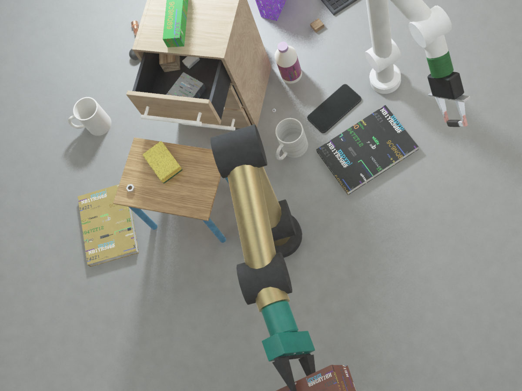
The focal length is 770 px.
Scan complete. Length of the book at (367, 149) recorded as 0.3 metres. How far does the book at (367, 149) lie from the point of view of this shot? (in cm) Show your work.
Real size = 30.0 cm (as stated)
Opposite edges: (332, 172), (402, 126)
Size in pixels = sqrt((402 - 332)^2 + (172 - 126)^2) = 84 px
Distance = focal length * real size / size in pixels = 770 * 30.0 / 84 = 275.0 cm
